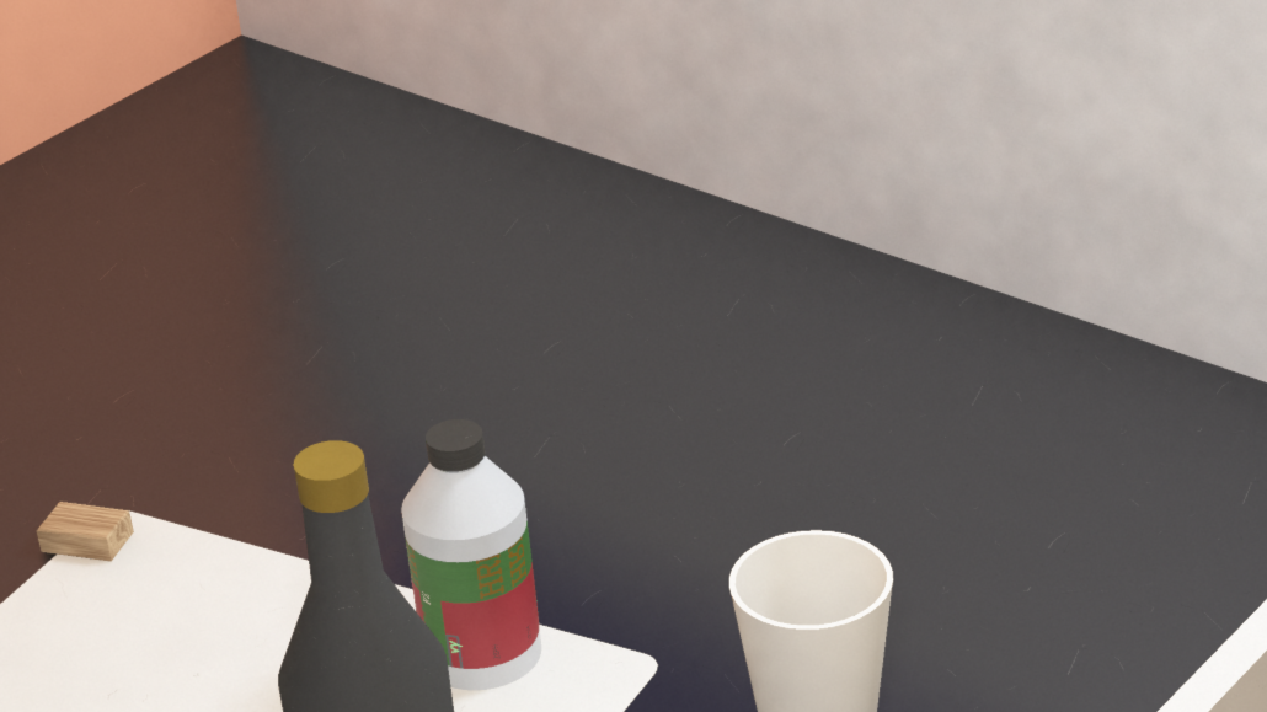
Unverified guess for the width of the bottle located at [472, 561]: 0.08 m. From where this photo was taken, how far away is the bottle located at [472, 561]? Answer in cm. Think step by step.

Actual span ≈ 6.4 cm
Edges: (409, 563), (529, 545)
Span in the image = sqrt((529 - 409)^2 + (563 - 545)^2) = 121 px
Focal length ≈ 3030 px
Depth = focal length * actual span / span in the image = 3030 * 6.4 / 121 = 160.3 cm
